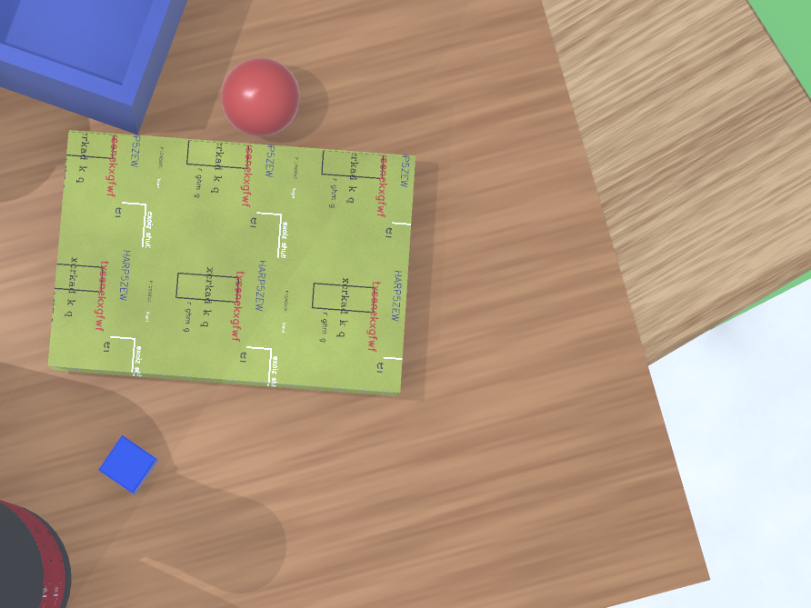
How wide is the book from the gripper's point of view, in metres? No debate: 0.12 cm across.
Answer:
That 0.12 cm doesn't fit this picture. I'd estimate 0.121 metres.
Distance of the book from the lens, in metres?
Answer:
Around 1.03 metres.
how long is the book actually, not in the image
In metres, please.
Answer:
Around 0.174 metres.
